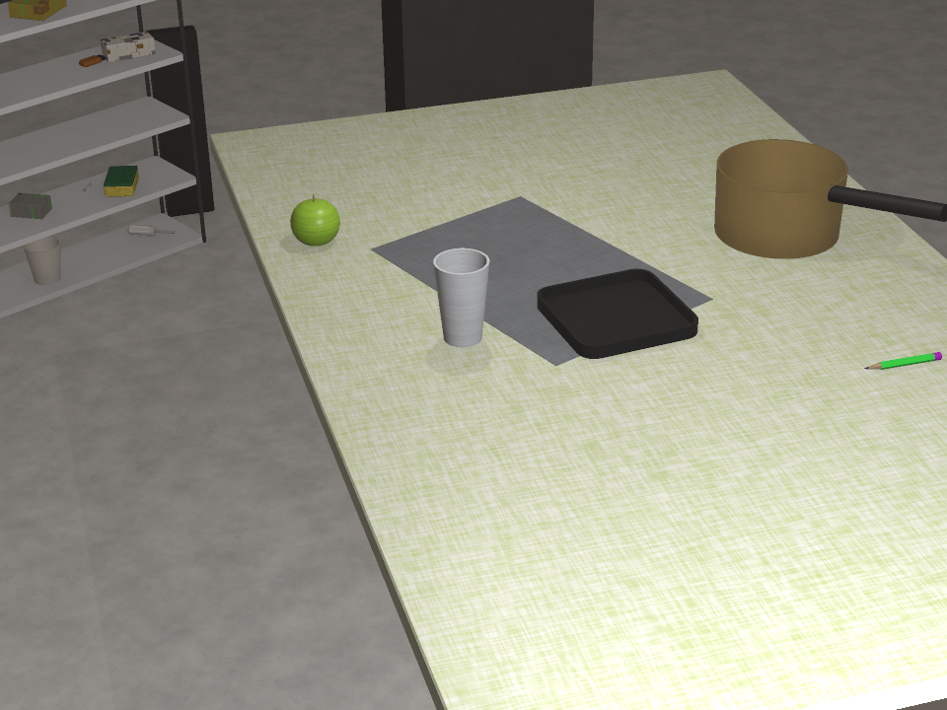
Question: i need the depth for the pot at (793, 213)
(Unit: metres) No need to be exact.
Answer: 2.2 m

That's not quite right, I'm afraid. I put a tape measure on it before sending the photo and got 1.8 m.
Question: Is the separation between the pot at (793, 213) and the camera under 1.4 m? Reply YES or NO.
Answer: NO

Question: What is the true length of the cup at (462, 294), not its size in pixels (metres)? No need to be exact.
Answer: 0.1 m

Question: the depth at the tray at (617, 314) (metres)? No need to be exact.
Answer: 1.7 m

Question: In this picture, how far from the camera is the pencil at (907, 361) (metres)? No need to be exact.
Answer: 1.6 m

